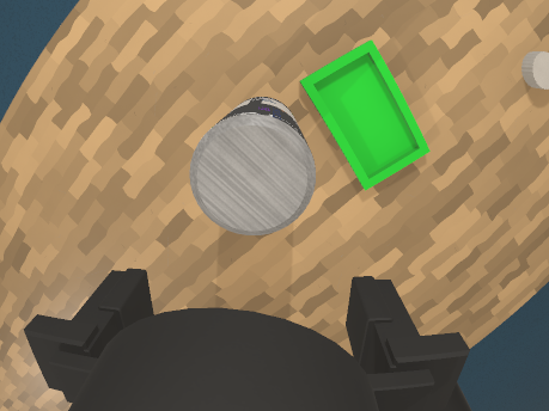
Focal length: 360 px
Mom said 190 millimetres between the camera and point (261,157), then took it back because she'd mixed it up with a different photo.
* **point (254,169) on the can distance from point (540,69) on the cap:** 271 millimetres
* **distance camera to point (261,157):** 140 millimetres
